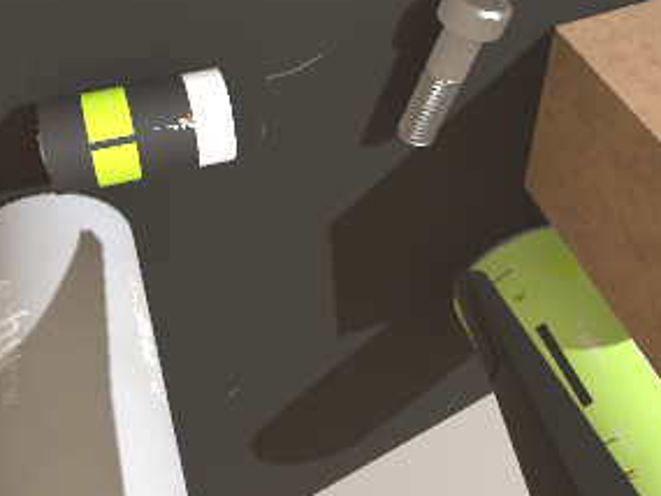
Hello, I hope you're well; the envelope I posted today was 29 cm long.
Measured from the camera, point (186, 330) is 31.6 cm away.
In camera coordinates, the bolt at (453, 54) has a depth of 22.8 cm.
